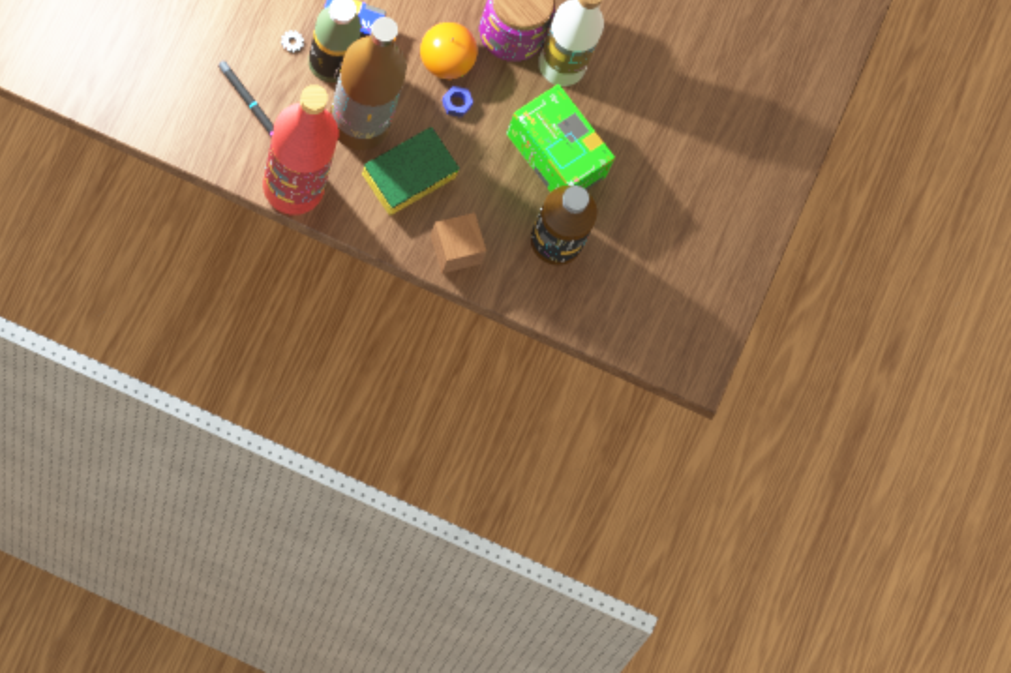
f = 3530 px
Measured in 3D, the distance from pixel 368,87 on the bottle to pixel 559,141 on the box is 28 cm.
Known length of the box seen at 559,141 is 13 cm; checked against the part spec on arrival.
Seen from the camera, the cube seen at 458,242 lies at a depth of 439 cm.
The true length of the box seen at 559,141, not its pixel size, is 13 cm.
